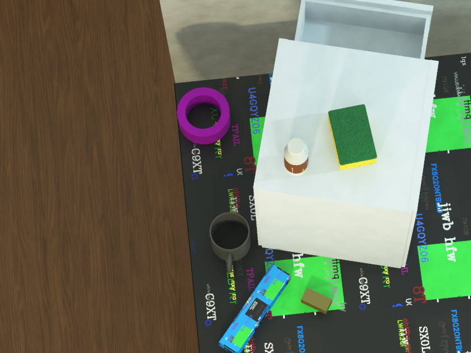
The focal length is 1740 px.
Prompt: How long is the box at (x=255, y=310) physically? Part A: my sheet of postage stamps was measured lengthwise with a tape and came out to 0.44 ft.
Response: 0.7 ft

